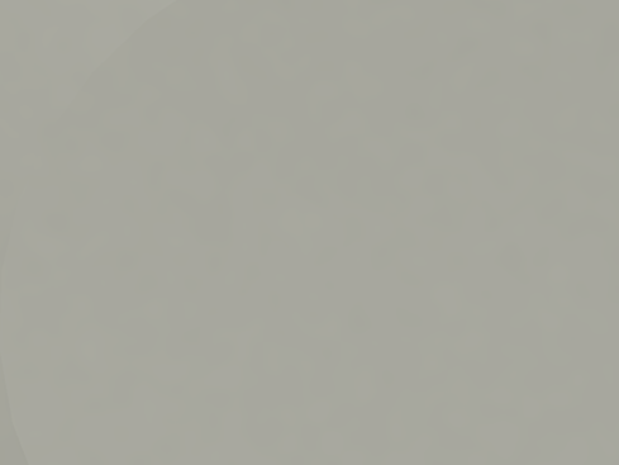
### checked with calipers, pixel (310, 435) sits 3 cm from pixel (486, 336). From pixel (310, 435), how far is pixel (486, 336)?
Straight line: 3 cm.

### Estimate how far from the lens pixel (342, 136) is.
Depth: 45 cm.

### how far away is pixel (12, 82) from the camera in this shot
The camera is 45 cm from pixel (12, 82).

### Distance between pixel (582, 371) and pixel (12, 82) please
It comes to 9 cm.

